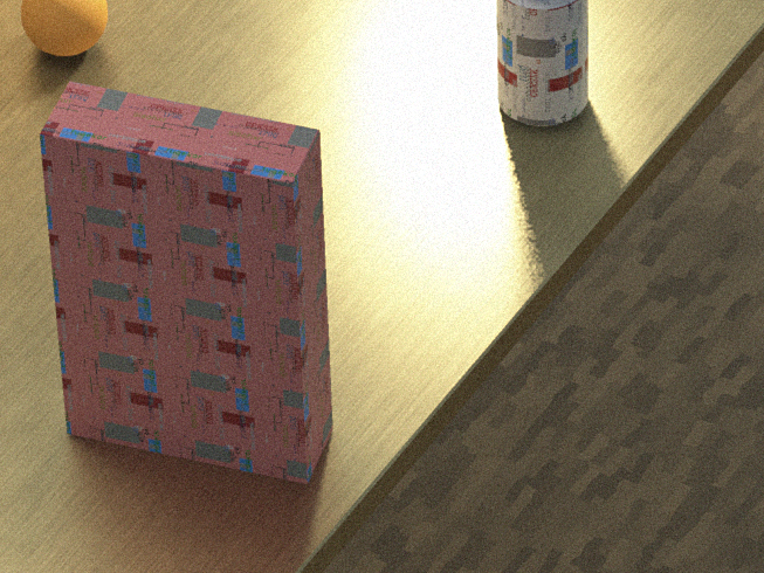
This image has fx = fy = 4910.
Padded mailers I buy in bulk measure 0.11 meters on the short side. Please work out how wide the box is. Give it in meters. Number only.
0.2

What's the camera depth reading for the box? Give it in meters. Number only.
3.51

